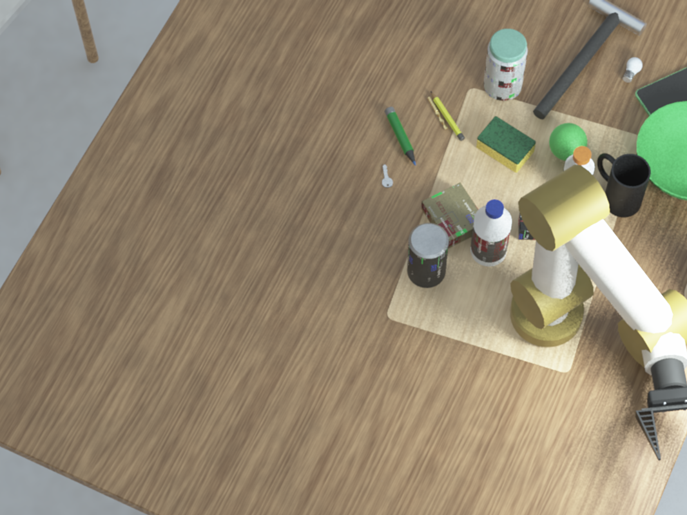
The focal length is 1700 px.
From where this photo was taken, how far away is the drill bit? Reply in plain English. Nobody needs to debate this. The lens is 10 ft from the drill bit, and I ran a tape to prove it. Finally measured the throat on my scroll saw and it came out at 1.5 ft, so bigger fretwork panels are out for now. 10 ft, going by the figure you gave.
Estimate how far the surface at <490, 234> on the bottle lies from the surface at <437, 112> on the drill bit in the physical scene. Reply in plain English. I get 1 ft.
